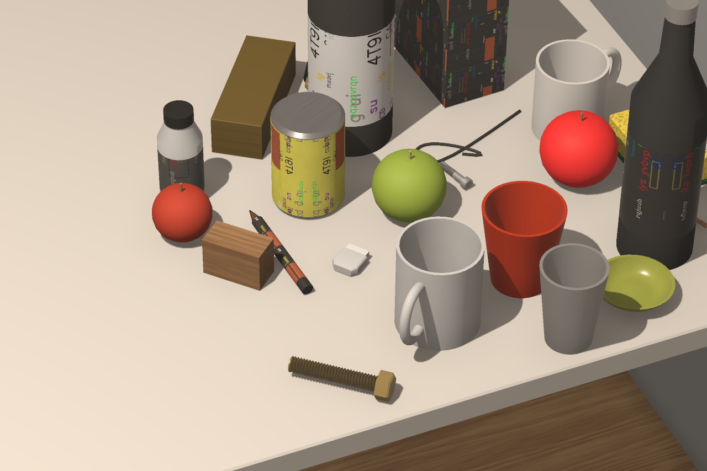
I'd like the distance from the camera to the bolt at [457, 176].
2.6 meters
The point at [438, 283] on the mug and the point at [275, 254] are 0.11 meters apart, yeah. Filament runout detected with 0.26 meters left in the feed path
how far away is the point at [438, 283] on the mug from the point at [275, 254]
0.11 meters
